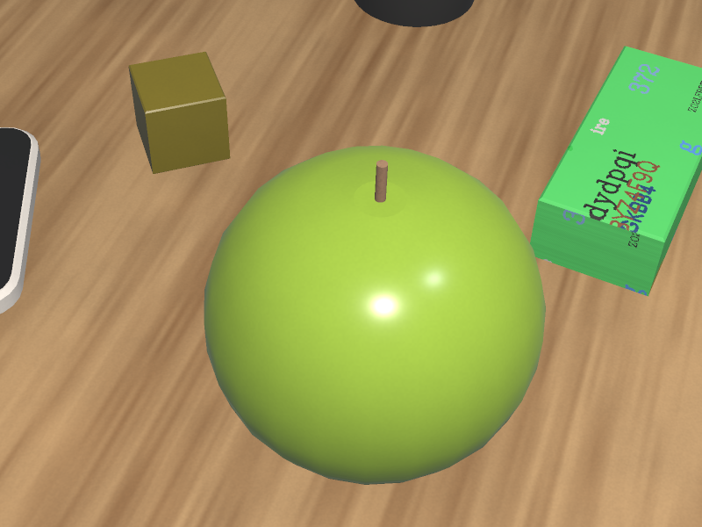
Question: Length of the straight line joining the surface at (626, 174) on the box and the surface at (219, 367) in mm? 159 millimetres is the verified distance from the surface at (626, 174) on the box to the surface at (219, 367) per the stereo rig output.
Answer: 159 millimetres

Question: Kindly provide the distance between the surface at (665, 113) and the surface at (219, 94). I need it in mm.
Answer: 154 millimetres

